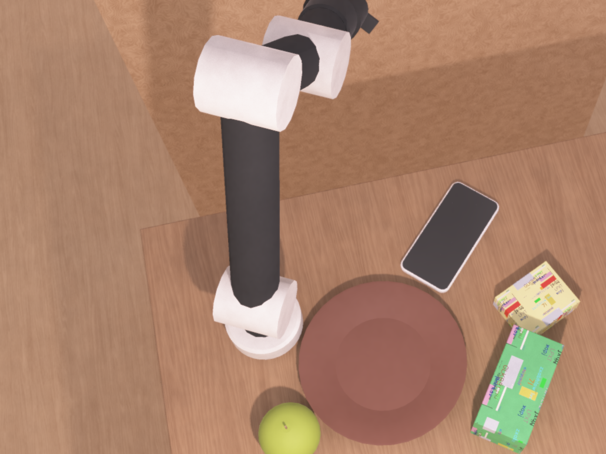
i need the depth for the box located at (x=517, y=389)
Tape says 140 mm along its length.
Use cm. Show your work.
Real span = 14.0 cm, as given
Opposite edges: (496, 443), (540, 335)
Apparent span = sqrt((540 - 496)^2 + (443 - 335)^2) = 117 px
Focal length: about 930 px
Depth = focal length * real span / apparent span = 930 * 14.0 / 117 = 111.3 cm
